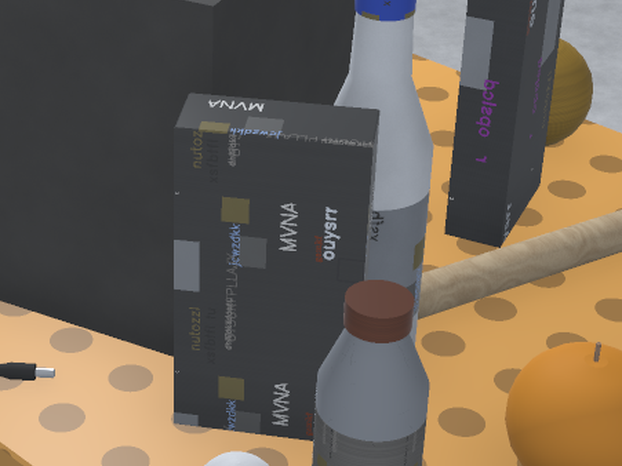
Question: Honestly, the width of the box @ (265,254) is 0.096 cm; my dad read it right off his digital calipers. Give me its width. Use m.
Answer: That 0.096 cm doesn't fit this picture. I'd estimate 0.096m.

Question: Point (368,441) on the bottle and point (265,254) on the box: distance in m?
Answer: 0.121m

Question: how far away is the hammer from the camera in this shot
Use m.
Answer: 0.948m

